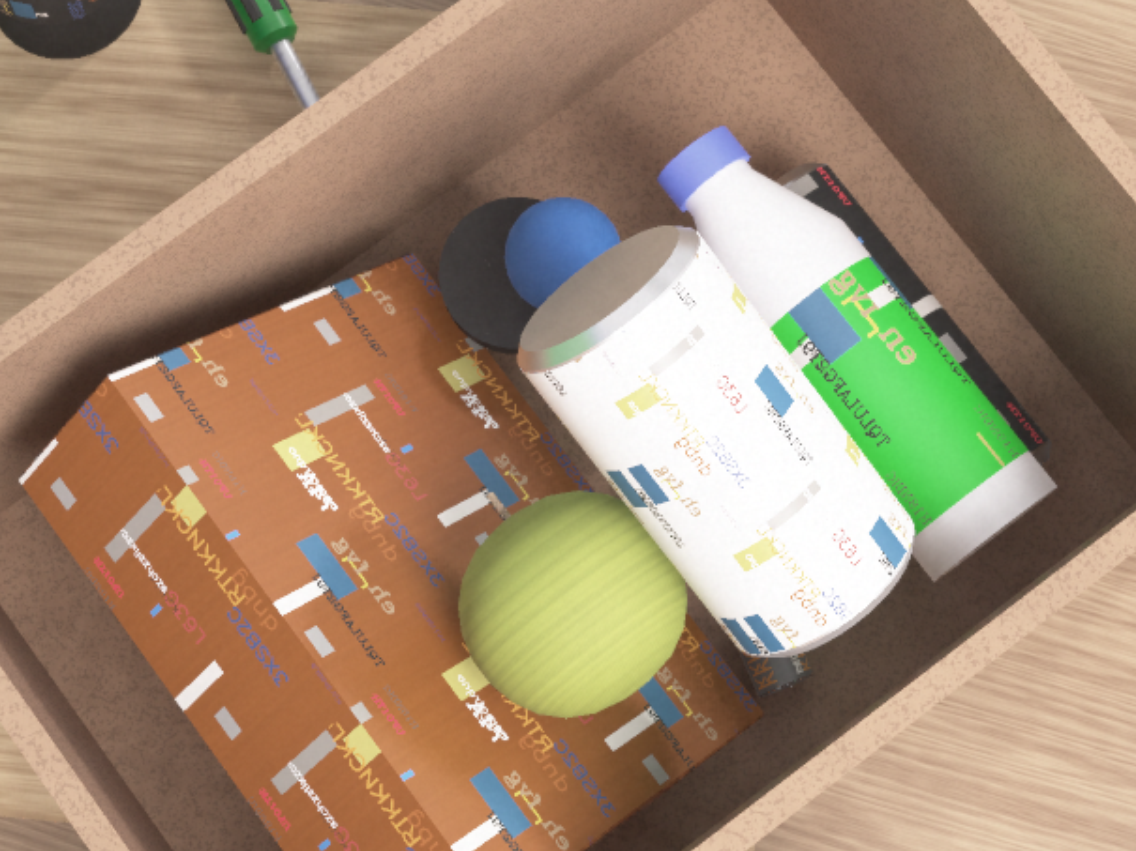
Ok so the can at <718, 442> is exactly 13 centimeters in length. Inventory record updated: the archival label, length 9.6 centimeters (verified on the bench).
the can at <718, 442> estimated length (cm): 13
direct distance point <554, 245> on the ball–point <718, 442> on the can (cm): 13.9
